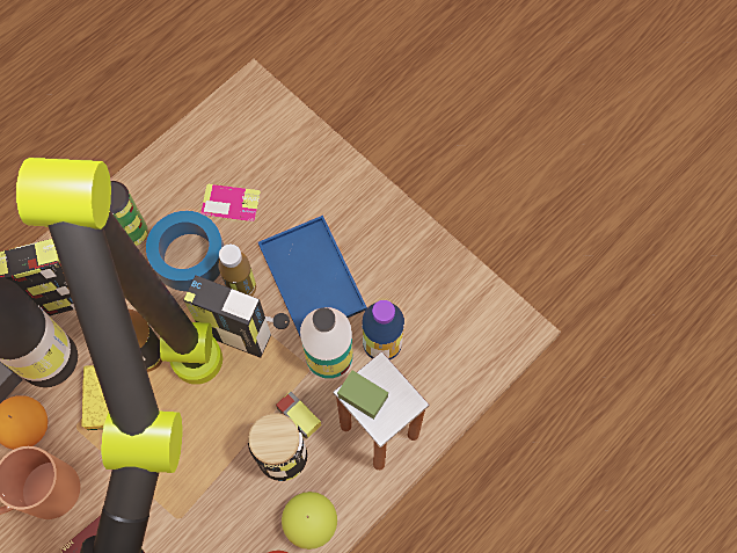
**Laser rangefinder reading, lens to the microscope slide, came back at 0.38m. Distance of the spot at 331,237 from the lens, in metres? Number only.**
1.52

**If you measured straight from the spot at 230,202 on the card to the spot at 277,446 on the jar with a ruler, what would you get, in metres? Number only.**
0.45

